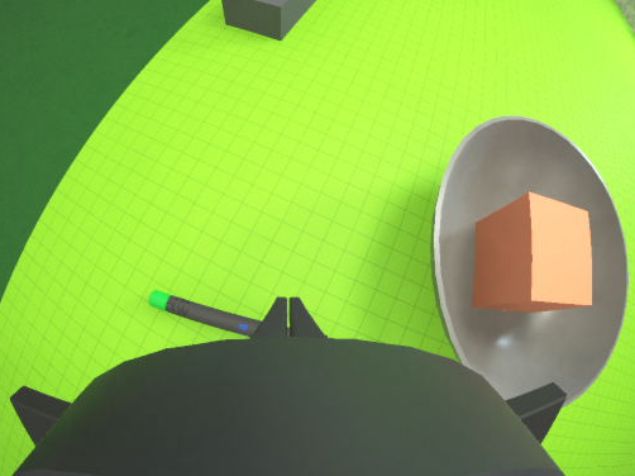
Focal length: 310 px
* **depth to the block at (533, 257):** 0.144 m
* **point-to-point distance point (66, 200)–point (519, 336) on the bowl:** 0.355 m
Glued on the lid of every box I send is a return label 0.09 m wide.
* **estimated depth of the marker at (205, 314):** 0.172 m
